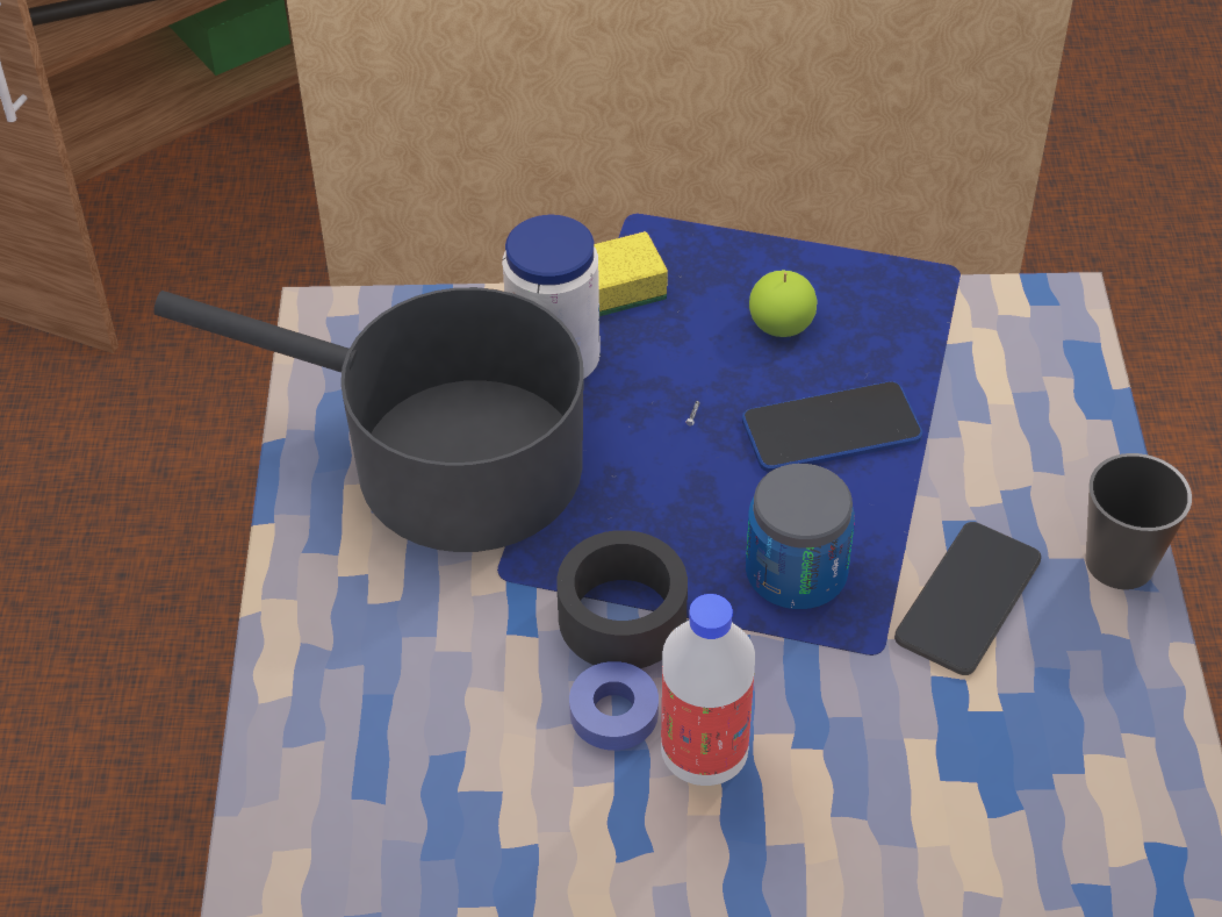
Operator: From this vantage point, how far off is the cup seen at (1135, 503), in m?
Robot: about 1.67 m
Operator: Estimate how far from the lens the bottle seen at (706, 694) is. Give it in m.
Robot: about 1.46 m
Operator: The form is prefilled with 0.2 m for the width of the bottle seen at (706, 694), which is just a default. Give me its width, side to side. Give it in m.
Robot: about 0.06 m
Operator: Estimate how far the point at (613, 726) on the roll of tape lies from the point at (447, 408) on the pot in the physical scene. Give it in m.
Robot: about 0.37 m
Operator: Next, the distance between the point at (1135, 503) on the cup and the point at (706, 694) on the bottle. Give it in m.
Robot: about 0.44 m
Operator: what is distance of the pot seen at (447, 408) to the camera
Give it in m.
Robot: about 1.81 m
